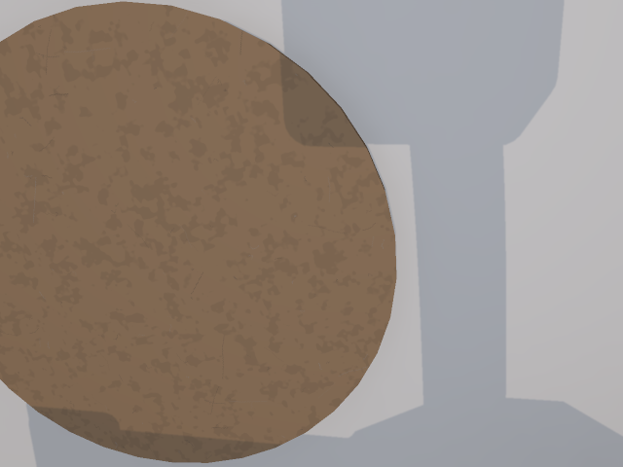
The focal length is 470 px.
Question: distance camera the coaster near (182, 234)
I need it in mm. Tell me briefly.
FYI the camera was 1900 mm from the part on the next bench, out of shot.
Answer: Roughly 92 mm from the viewpoint.

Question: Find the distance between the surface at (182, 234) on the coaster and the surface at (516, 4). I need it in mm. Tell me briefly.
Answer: That's roughly 72 mm.

